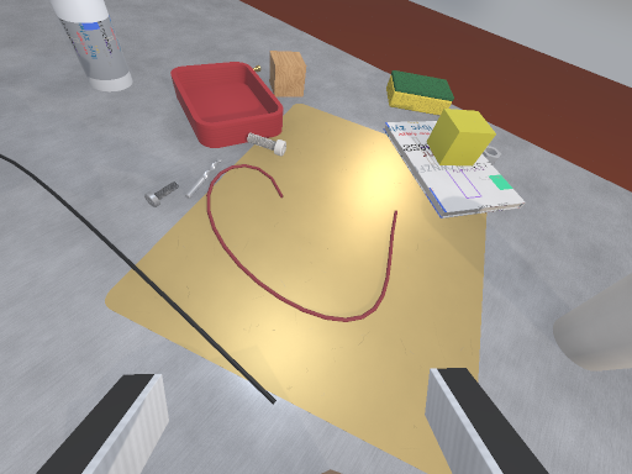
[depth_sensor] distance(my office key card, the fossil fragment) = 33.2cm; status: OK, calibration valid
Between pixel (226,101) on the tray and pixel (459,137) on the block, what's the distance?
Approximately 31.2cm.
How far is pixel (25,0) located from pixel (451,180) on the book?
Approximately 78cm.
